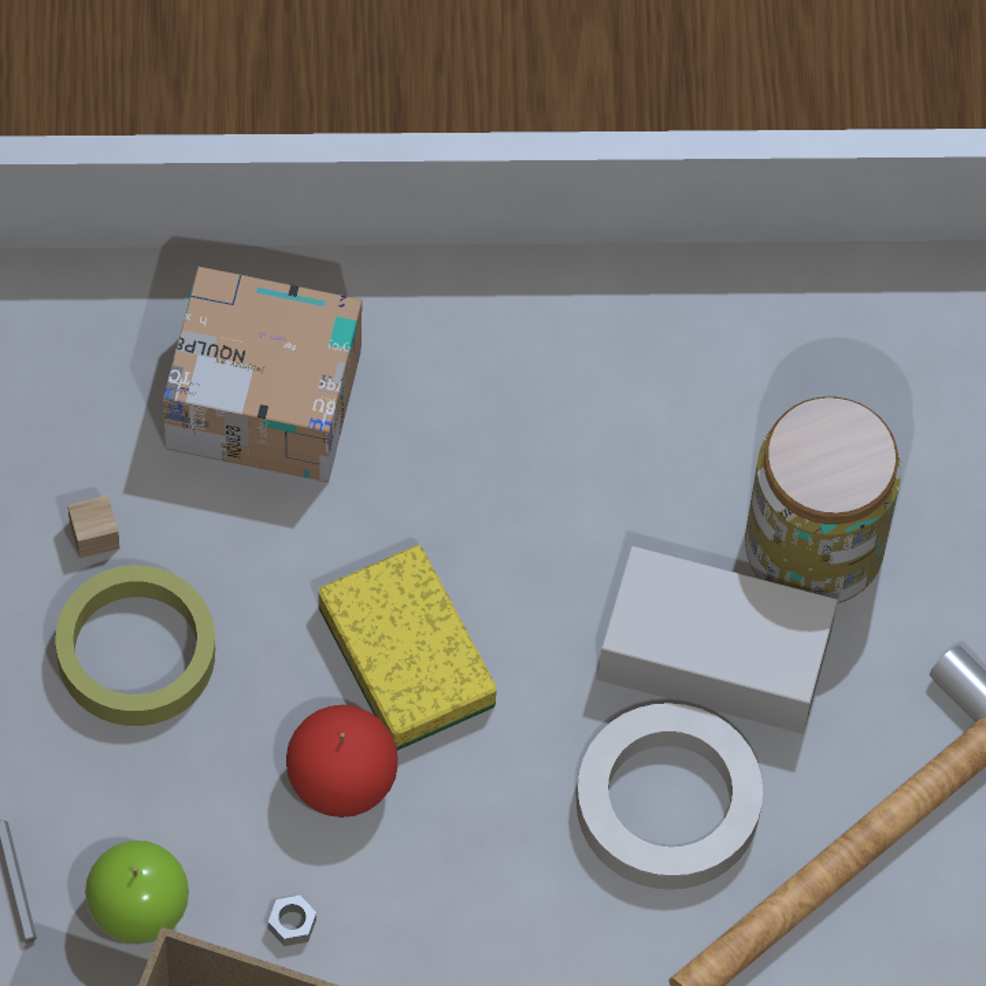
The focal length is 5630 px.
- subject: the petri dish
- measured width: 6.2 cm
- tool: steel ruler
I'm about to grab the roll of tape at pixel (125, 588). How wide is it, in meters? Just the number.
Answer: 0.1
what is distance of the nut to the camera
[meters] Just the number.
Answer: 3.4
